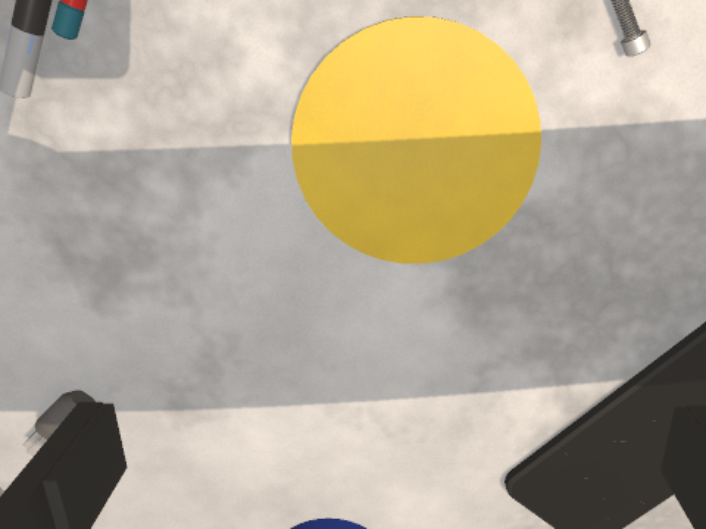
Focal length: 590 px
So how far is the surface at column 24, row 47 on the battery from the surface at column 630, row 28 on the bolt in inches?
8.6 inches.
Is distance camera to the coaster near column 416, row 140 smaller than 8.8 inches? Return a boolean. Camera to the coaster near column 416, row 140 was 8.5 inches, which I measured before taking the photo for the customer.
True.
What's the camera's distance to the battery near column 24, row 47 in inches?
8 inches.
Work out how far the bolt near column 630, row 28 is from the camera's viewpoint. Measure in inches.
7.6 inches.
